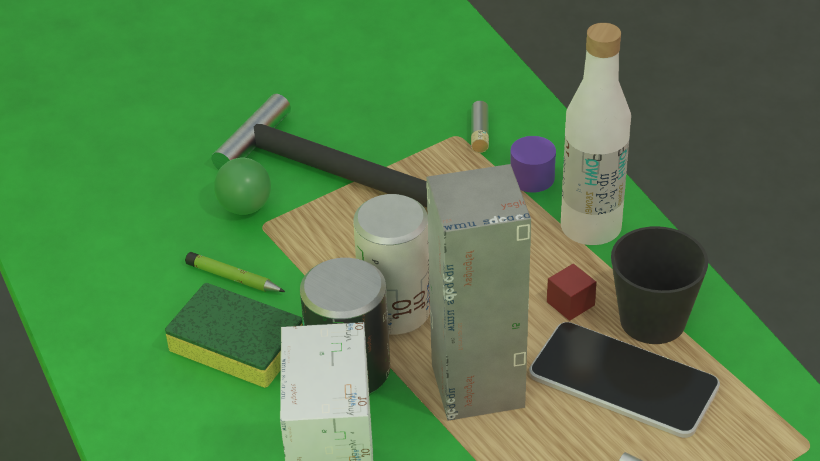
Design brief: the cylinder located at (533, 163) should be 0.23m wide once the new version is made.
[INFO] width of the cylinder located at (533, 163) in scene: 0.04m.
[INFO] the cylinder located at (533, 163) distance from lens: 1.58m.
